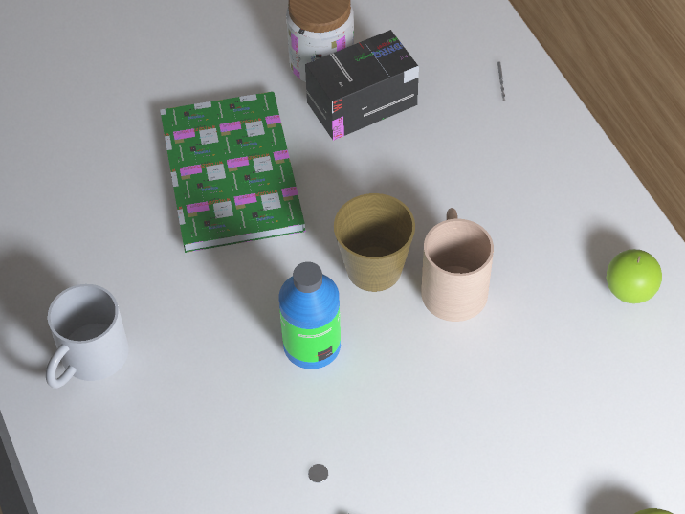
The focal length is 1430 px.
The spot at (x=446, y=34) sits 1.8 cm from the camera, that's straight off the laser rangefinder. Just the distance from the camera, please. That 1.8 cm doesn't fit this picture. I'd estimate 1.83 m.
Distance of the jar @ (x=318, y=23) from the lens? 1.7 m
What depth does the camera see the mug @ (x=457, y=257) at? 1.61 m
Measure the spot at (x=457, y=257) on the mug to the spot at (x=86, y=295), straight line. 0.41 m
